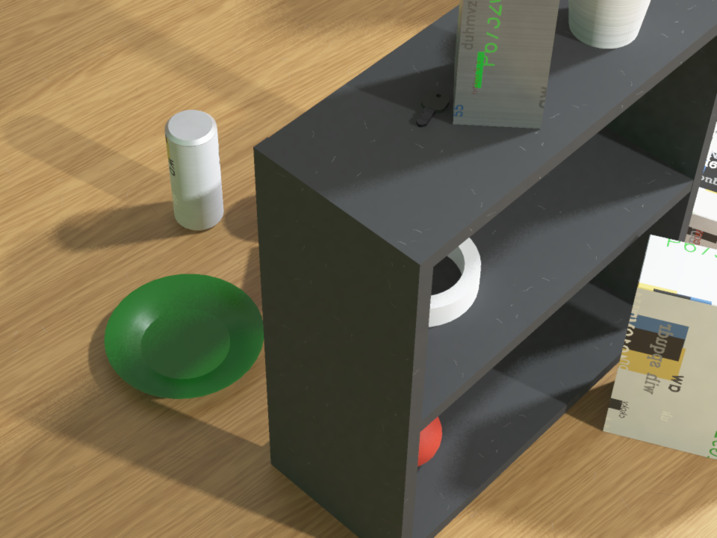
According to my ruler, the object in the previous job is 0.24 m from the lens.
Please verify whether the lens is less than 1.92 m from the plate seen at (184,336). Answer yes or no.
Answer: yes
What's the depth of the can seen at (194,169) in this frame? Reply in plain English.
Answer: The distance between the lens and the can seen at (194,169) is 1.53 m.
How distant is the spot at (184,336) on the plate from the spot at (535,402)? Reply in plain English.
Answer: The vector from the spot at (184,336) on the plate to the spot at (535,402) has a length of 0.36 m.
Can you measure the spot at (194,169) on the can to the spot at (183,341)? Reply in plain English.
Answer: Going straight from the spot at (194,169) on the can to the spot at (183,341) covers 0.18 m.
